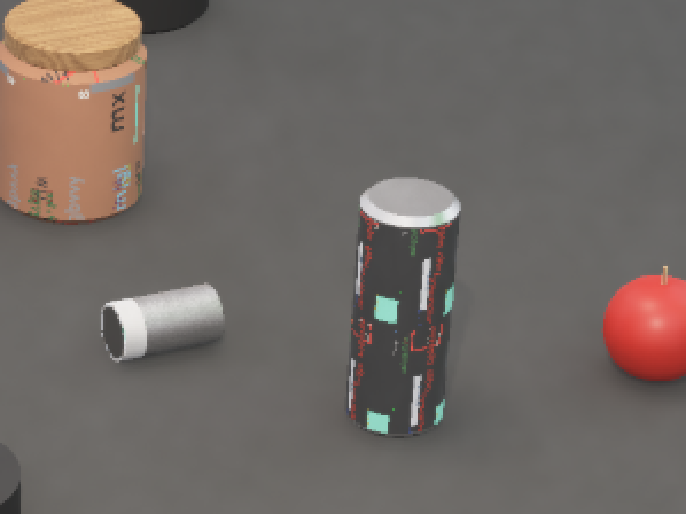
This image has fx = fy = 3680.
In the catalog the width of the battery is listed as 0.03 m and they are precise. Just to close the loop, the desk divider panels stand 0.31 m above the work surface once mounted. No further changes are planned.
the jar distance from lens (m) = 2.1
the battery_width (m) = 0.03
